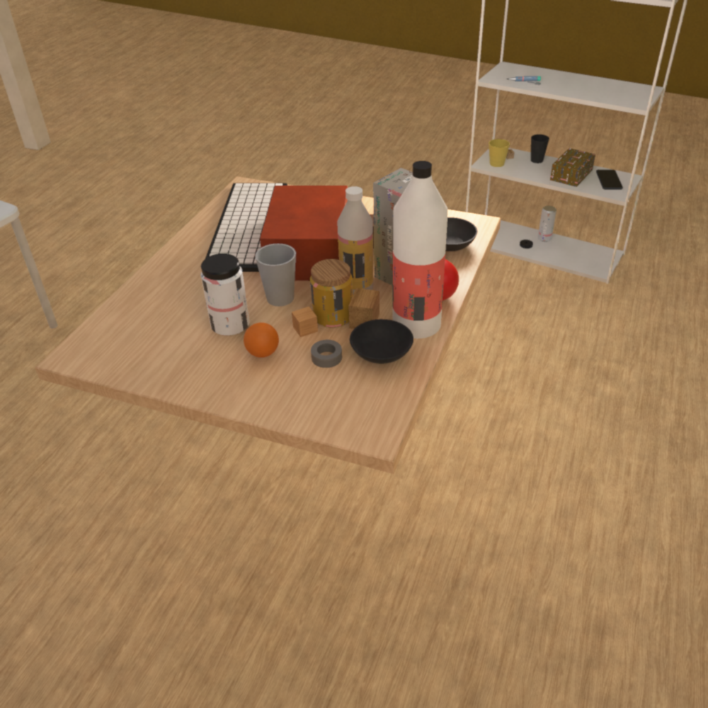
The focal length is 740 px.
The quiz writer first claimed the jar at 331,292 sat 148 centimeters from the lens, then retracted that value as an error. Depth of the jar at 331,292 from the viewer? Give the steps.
Real size ≈ 7.2 cm
Edge pixels: (311, 293), (352, 293)
Size in the image = 352 - 311 = 41 px
Depth = focal length · real size / size in the image = 740 · 7.2 / 41 = 130.0 cm
